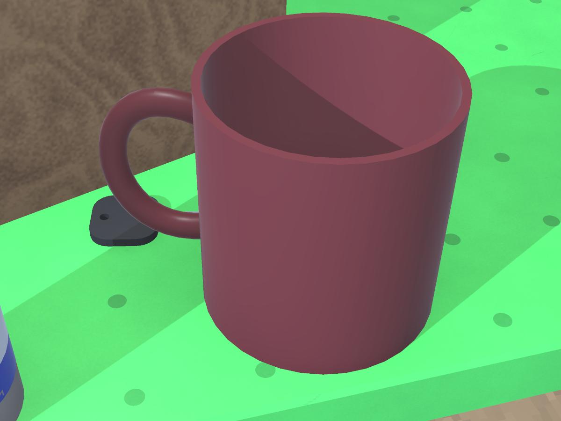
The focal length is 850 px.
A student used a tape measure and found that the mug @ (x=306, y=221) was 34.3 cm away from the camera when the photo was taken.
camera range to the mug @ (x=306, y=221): 34.3 cm
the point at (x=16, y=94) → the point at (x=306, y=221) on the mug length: 18.7 cm
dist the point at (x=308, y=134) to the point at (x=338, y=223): 12.3 cm
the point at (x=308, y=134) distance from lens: 45.6 cm
